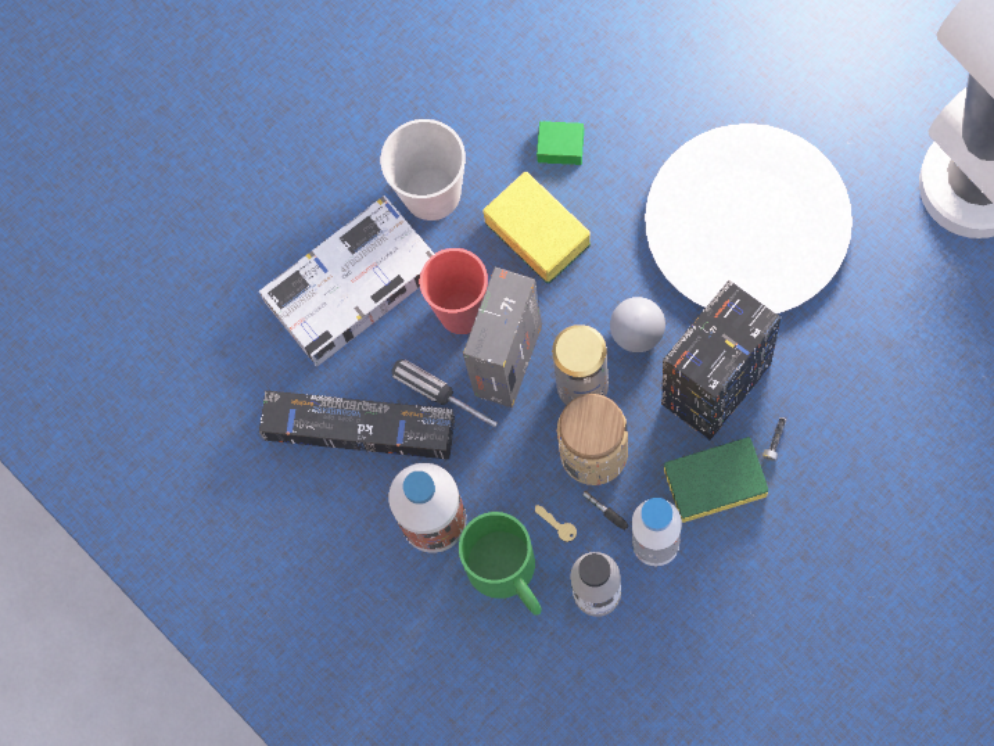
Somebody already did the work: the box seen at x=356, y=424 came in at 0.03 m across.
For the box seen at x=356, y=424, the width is 0.03 m.
